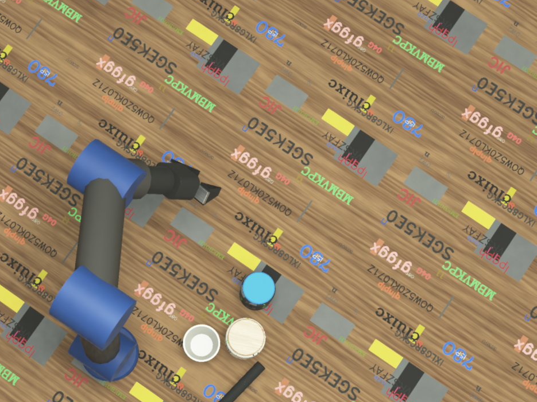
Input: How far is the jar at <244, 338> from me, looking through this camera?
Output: Around 2.02 m.
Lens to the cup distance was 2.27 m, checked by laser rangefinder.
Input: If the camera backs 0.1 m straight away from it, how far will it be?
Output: Going by the figure you gave, it's 2.37 m.
